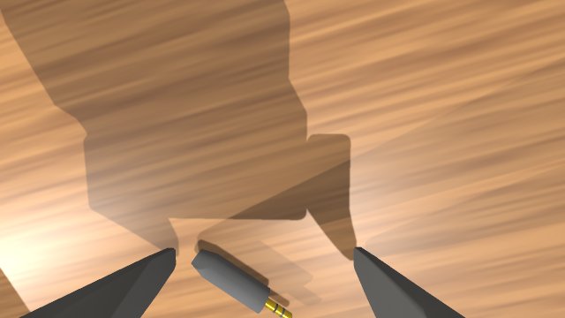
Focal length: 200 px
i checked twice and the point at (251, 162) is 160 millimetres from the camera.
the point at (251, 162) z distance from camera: 160 millimetres.
